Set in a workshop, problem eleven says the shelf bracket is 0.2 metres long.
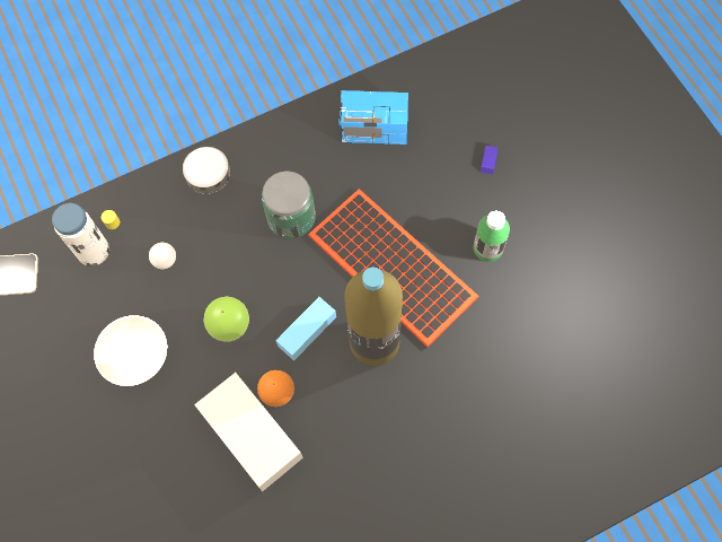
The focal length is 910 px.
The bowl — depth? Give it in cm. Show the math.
Real size ~ 12.2 cm
Edge pixels: (95, 350), (166, 350)
Size in the image = 166 - 95 = 71 px
Distance = focal length * real size / size in the image = 910 * 12.2 / 71 = 156.4 cm
